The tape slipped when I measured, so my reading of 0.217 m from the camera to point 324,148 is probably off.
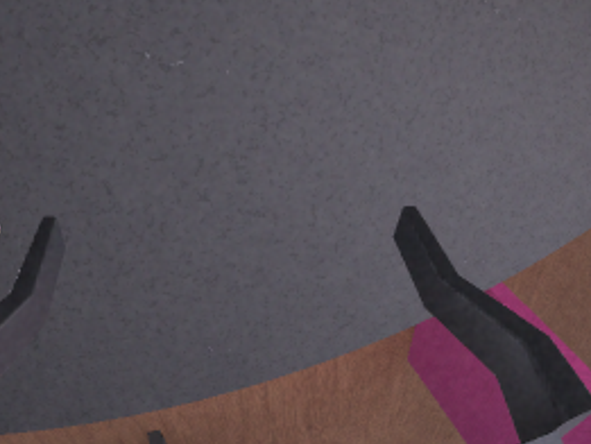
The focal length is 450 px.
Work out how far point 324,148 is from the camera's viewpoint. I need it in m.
0.255 m
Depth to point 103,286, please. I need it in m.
0.249 m
